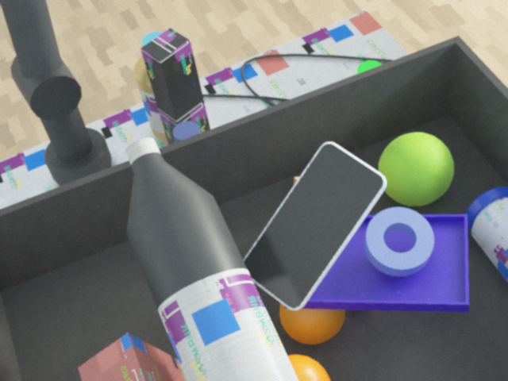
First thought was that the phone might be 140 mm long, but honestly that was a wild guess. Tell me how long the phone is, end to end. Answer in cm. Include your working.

Distance ≈ 77.5 cm
Opposite edges: (267, 292), (358, 159)
Span in pixels = sqrt((358 - 267)^2 + (292 - 159)^2) = 161 px
Focal length ≈ 810 px
Real span = distance * span in pixels / focal length = 77.5 * 161 / 810 = 15.4 cm
